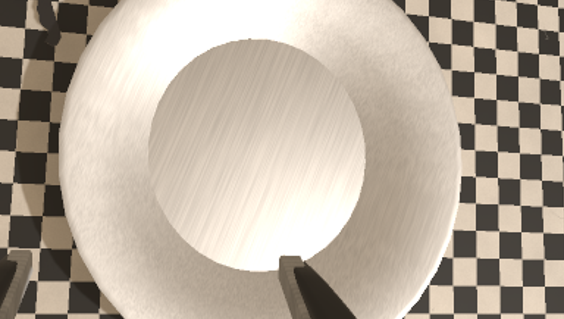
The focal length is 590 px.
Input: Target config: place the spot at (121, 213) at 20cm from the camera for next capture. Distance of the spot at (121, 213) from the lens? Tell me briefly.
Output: The spot at (121, 213) sits 25.9cm from the camera.
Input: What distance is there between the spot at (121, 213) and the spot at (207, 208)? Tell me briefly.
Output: A string stretched from the spot at (121, 213) to the spot at (207, 208) would measure 4.4cm.
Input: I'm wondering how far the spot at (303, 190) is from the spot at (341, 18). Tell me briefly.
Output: A straight line from the spot at (341, 18) to the spot at (303, 190) would be 8.9cm long.
